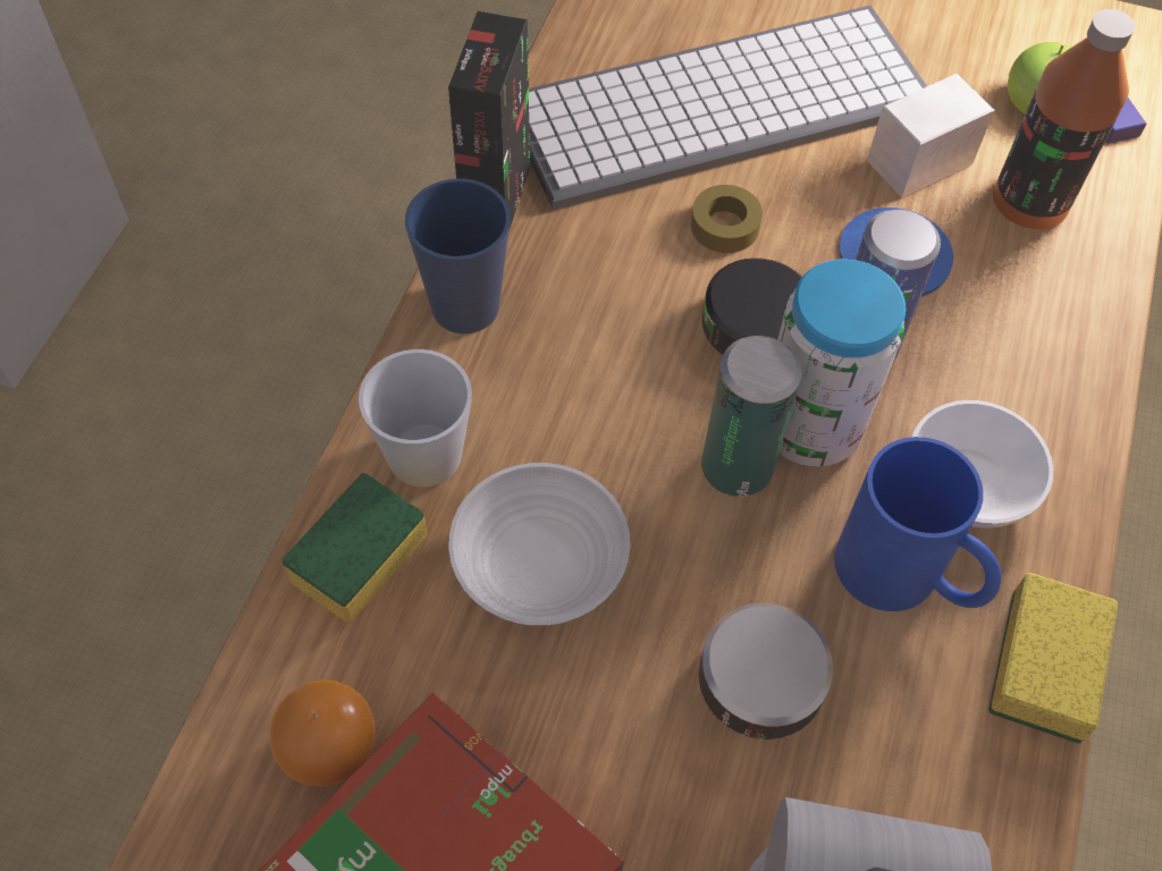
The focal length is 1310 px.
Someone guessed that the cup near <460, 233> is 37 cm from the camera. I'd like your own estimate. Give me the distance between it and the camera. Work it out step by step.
True span: about 6.7 cm
Edge pixels: (419, 268), (506, 241)
Span in the image = sqrt((506 - 419)^2 + (268 - 241)^2) = 91 px
Depth = focal length * true span / span in the image = 1310 * 6.7 / 91 = 96.5 cm
